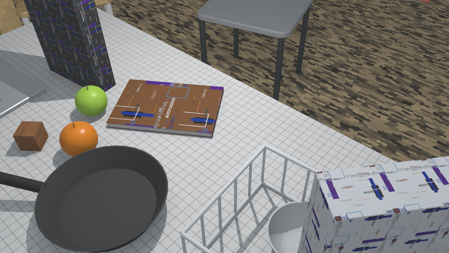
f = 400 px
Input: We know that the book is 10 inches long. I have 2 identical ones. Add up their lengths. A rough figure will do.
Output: 20 inches
